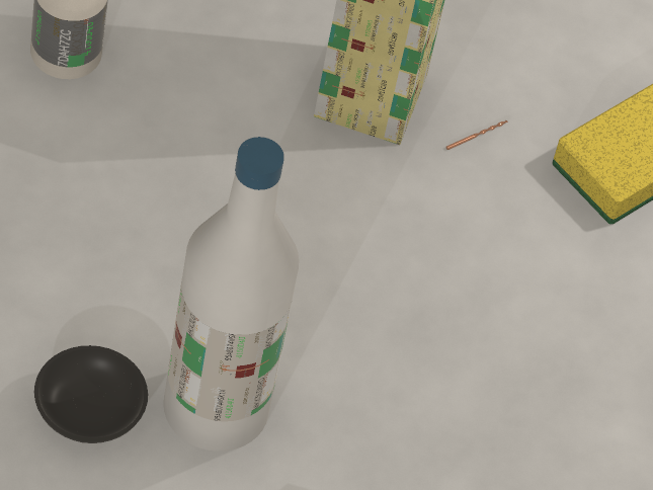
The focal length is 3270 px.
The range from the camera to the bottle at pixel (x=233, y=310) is 2.18 meters.
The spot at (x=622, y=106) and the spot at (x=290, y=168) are 0.26 meters apart.
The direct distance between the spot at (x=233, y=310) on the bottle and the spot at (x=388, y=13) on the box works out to 0.31 meters.
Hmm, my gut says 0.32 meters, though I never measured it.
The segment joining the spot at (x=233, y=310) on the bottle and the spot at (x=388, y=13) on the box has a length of 0.31 meters.
